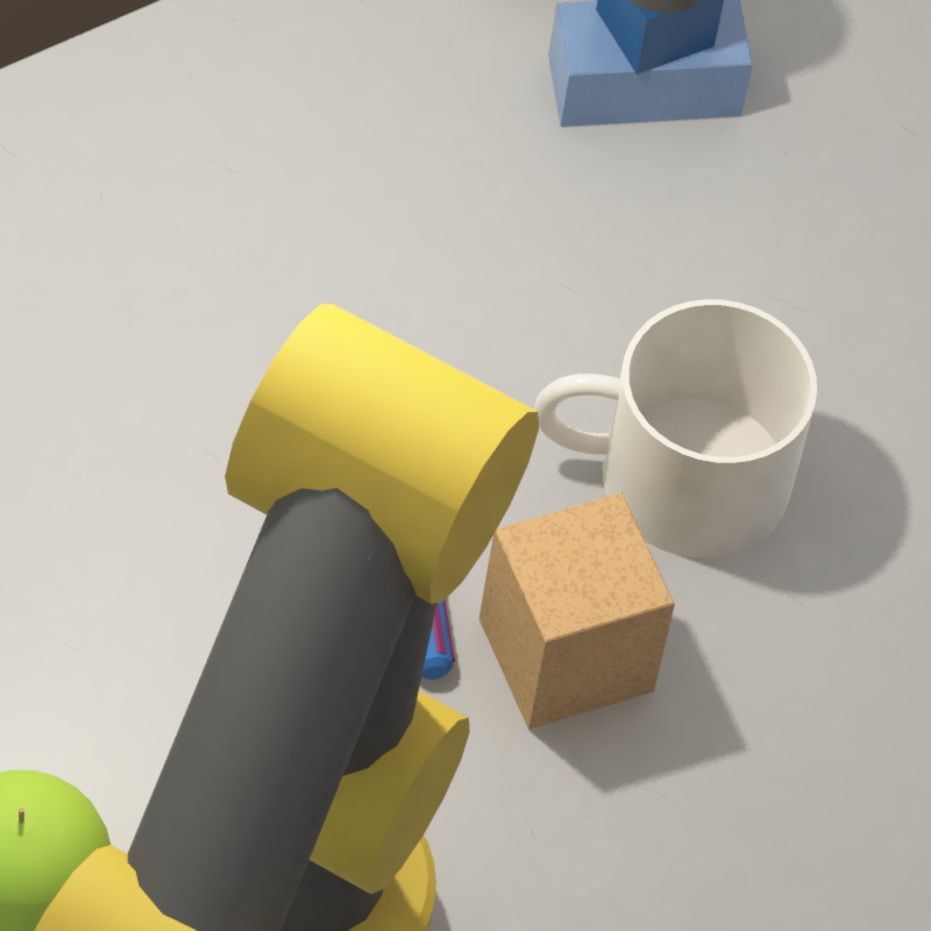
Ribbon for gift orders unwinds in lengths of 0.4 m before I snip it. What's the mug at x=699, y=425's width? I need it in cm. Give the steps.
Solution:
Depth: about 225.5 cm
Edge pixels: (622, 493), (791, 333)
Span in the image = sqrt((791 - 622)^2 + (493 - 333)^2) = 233 px
Focal length: about 4860 px
Actual span = depth * span in the image / focal length = 225.5 * 233 / 4860 = 10.8 cm
